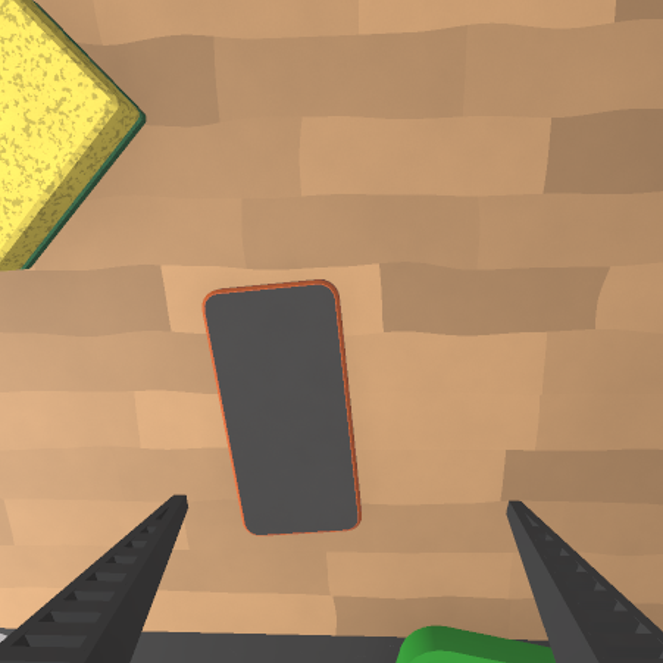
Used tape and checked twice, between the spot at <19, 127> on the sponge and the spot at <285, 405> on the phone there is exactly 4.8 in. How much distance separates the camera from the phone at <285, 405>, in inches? around 6.6 in
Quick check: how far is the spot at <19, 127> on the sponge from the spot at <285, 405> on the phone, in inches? 4.8 in
